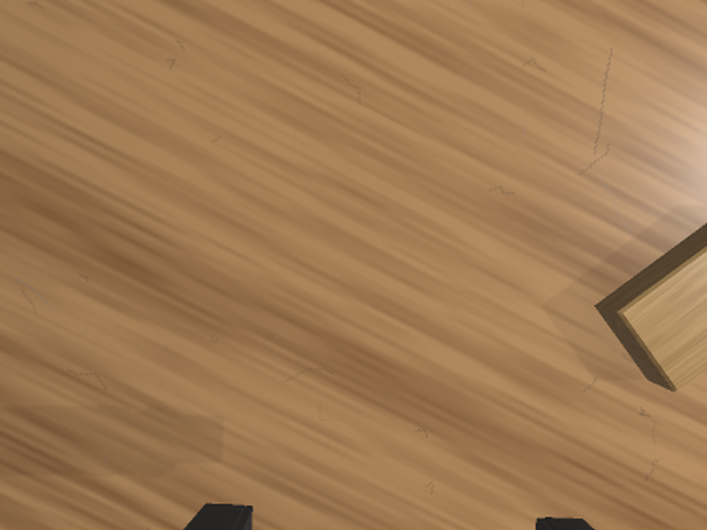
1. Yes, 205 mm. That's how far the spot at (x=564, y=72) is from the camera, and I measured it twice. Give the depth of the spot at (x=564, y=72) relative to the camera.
205 mm
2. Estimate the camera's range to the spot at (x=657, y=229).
Roughly 209 mm
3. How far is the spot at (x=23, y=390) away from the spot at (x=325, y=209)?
Roughly 112 mm
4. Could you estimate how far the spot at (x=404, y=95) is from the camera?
Roughly 204 mm
